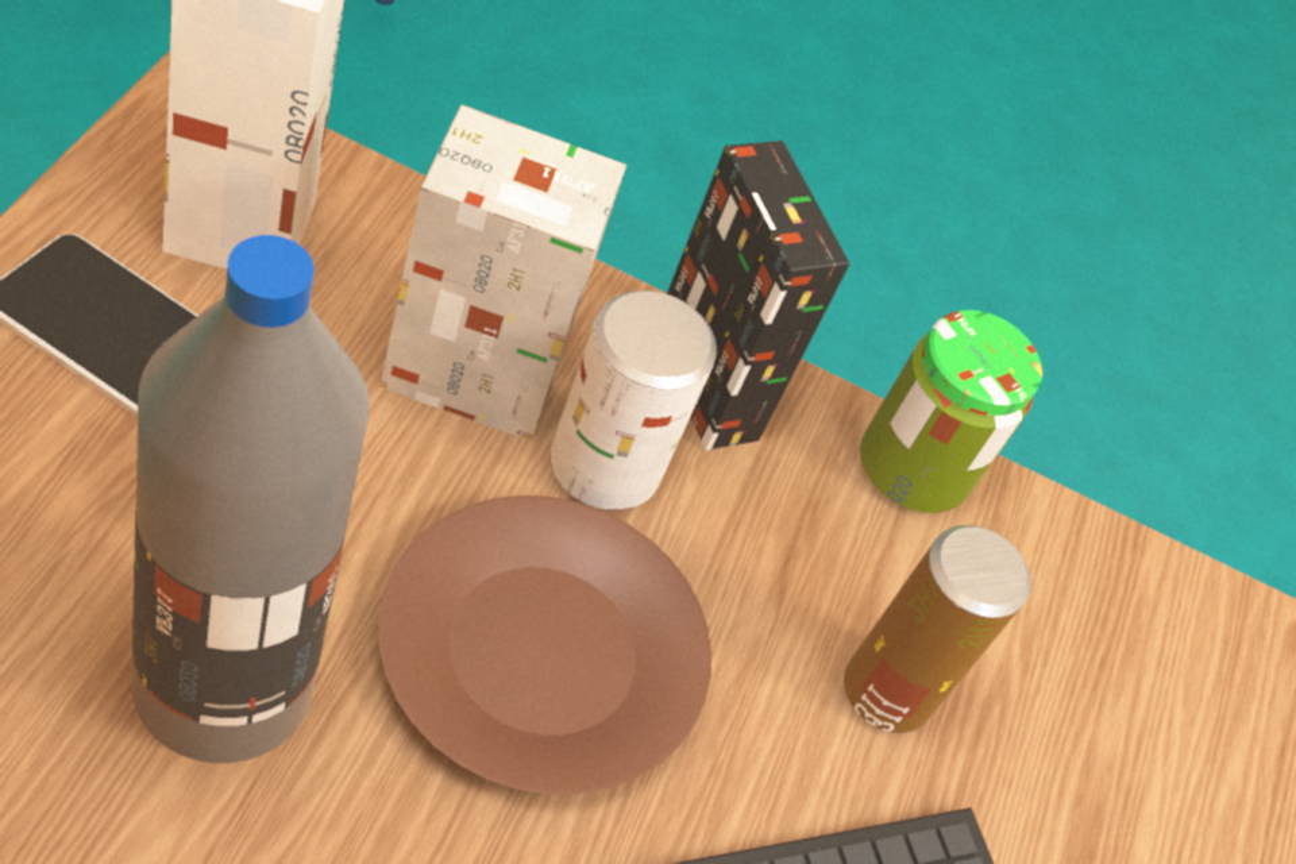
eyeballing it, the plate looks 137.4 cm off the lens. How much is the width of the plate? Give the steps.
Depth ≈ 87.5 cm
Edge pixels: (380, 644), (709, 644)
Apparent span = 709 − 380 = 329 px
Focal length ≈ 1680 px
Physical span = depth × apparent span / focal length = 87.5 × 329 / 1680 = 17.1 cm
